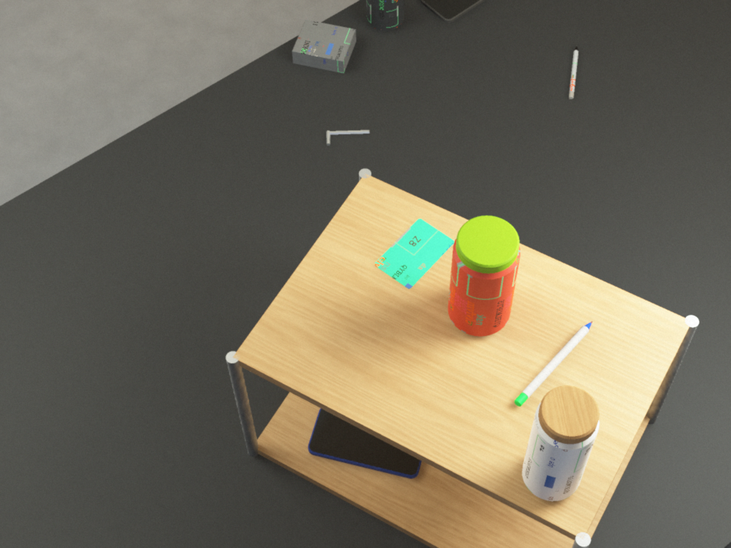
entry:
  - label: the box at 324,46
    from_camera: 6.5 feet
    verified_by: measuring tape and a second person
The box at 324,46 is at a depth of 6.5 feet.
